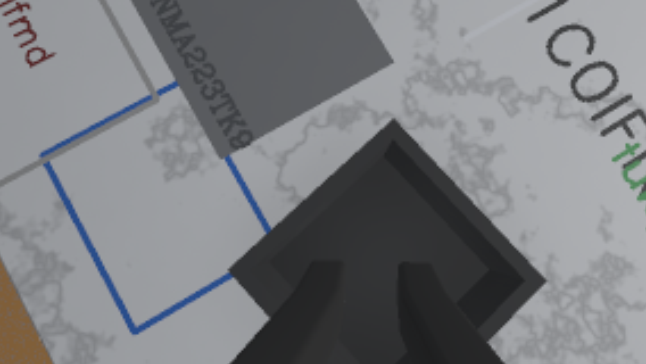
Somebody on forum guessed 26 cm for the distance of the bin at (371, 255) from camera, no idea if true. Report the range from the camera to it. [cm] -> Looks like 28.9cm.
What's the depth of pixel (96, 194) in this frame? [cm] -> 30cm.
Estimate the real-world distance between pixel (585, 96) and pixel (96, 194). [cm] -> It's about 27.2cm.
